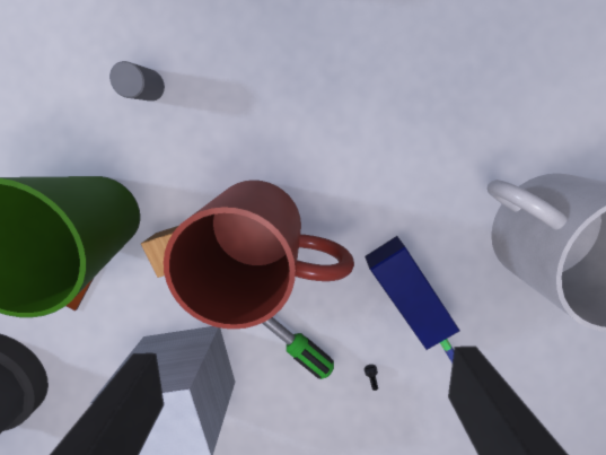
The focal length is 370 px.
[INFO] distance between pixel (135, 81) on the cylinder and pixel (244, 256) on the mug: 13.7 cm
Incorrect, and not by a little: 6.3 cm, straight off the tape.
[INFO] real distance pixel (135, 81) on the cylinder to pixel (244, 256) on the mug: 6.3 cm
